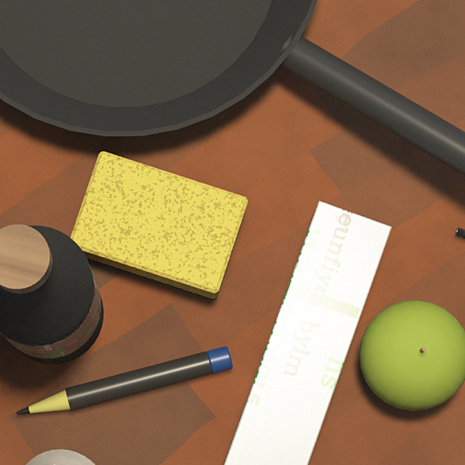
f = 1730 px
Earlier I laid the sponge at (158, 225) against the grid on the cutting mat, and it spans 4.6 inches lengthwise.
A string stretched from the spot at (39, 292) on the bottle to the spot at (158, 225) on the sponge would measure 9.2 inches.
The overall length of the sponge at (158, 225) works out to 4.6 inches.
